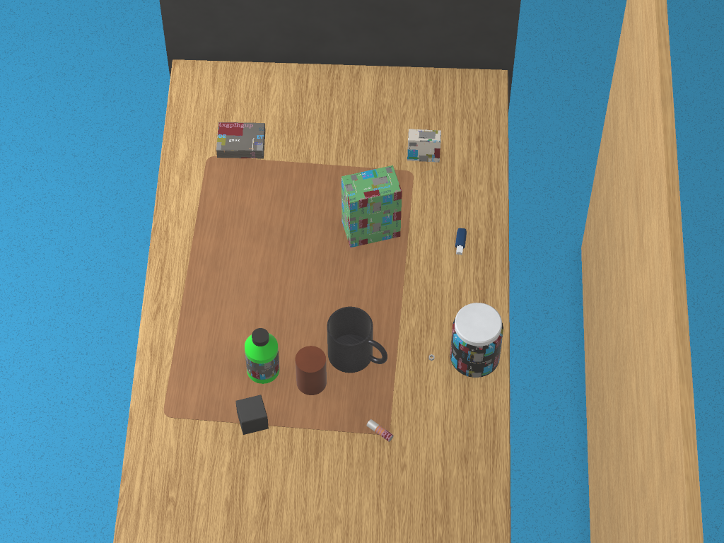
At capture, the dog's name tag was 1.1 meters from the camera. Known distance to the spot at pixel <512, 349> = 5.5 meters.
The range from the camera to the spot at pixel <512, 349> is 5.5 meters.
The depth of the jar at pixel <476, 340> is 4.29 meters.
